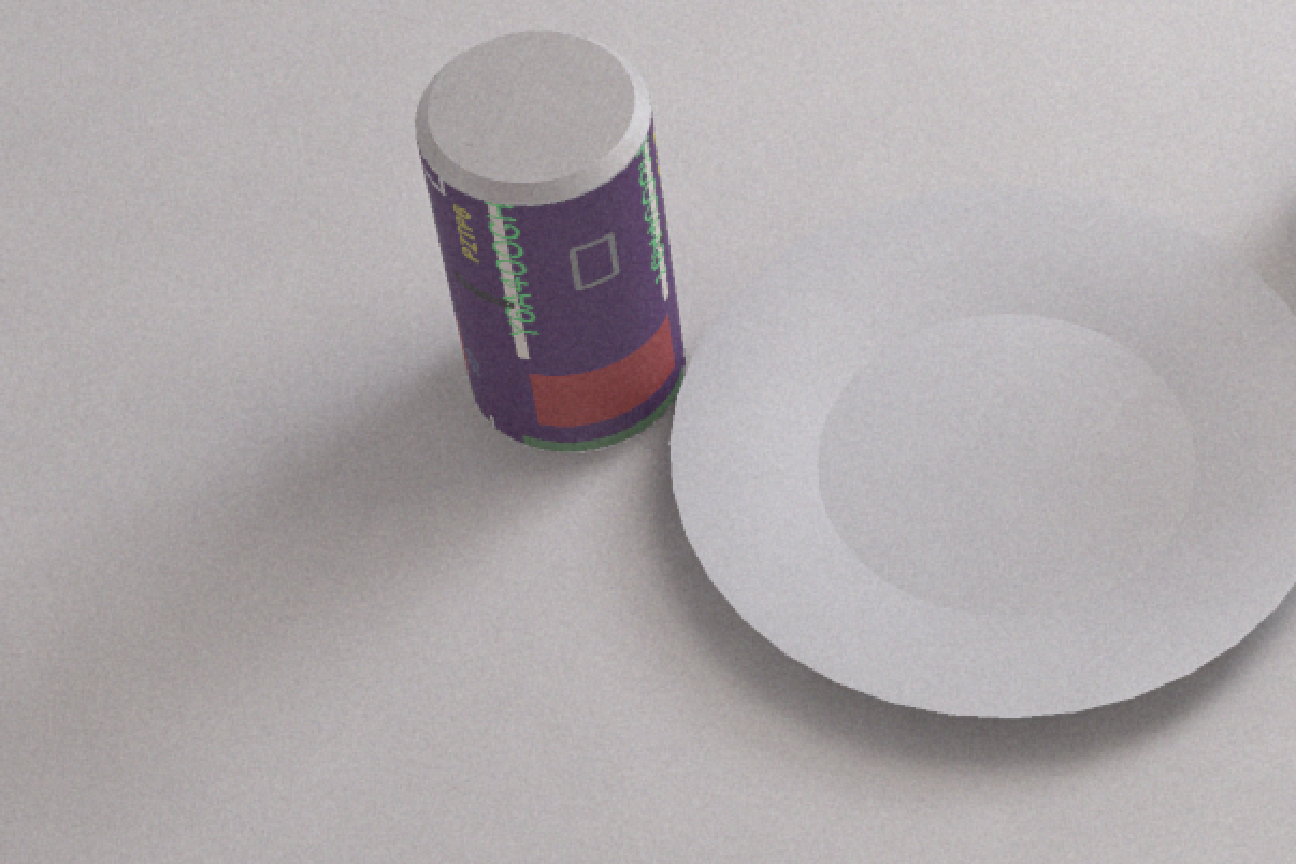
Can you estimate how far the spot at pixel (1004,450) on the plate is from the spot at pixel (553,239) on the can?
About 6.3 in.
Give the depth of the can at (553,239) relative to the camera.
Maybe 37.2 in.
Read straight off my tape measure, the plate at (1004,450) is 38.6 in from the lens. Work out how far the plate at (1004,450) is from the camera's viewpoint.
According to the information above, 38.6 in.
